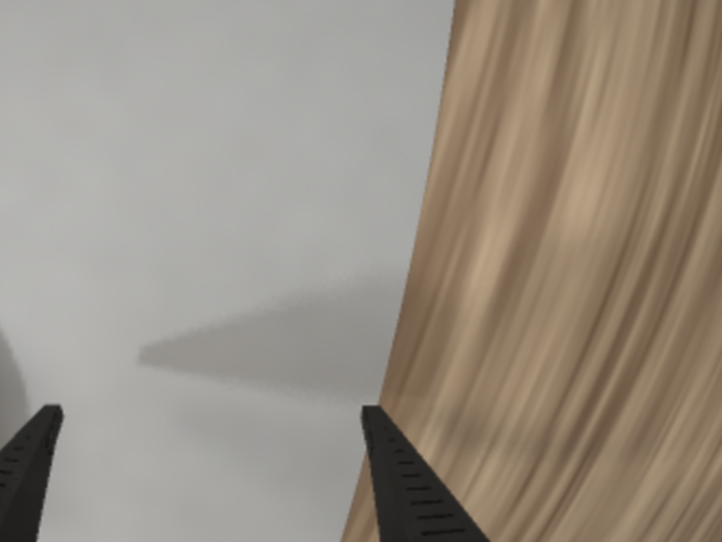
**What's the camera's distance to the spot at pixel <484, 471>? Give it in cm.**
18

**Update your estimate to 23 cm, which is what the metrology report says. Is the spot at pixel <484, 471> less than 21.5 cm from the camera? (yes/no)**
No

